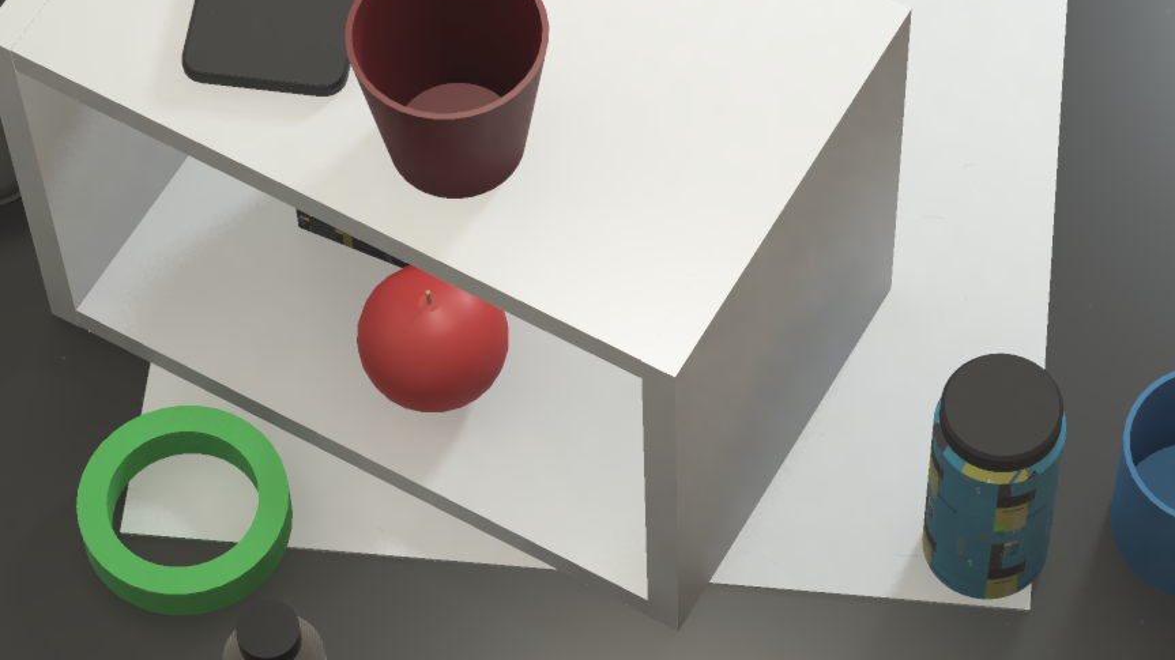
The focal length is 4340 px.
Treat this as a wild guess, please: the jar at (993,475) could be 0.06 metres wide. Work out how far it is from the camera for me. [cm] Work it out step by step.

Actual size ~ 6.2 cm
Endpoints: (928, 469), (1058, 482)
Size in pixels = sqrt((1058 - 928)**2 + (482 - 469)**2) = 131 px
Depth = focal length * actual size / size in pixels = 4340 * 6.2 / 131 = 205.4 cm
